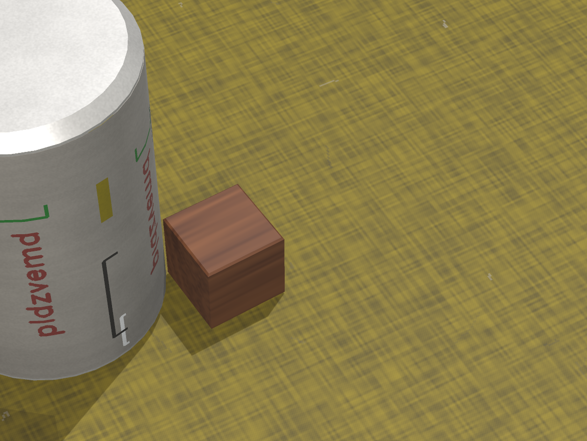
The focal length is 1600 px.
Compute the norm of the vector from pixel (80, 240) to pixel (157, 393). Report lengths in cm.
Close to 6.8 cm.

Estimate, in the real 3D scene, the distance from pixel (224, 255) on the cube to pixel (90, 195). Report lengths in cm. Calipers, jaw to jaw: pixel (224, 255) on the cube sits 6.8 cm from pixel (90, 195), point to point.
According to the information above, 6.8 cm.

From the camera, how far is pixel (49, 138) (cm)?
41.8 cm.

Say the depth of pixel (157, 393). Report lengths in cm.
The depth is 49.5 cm.

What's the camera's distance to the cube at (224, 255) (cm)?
The depth is 49.5 cm.

